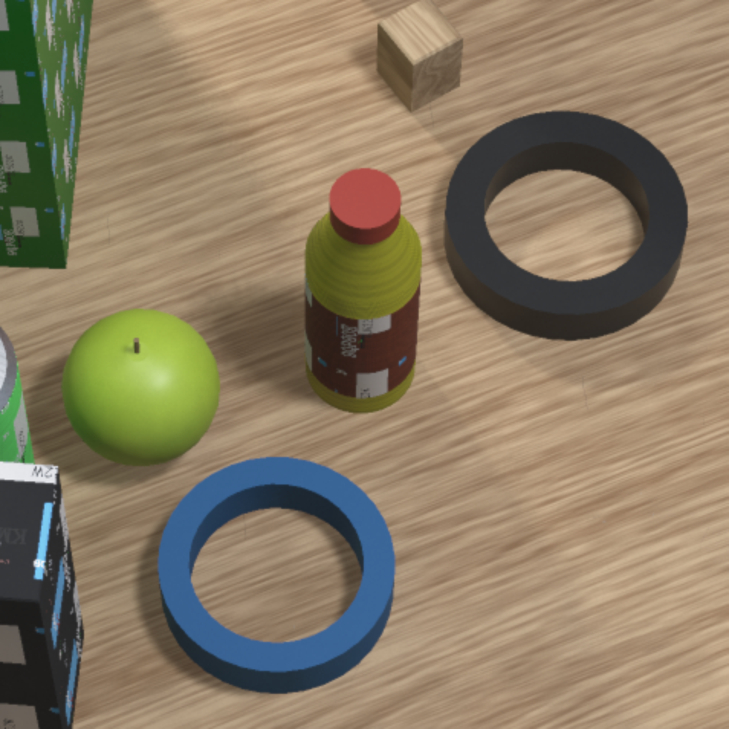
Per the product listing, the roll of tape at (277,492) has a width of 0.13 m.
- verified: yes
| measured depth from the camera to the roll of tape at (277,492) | 1.69 m. |
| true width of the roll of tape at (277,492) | 0.13 m. |
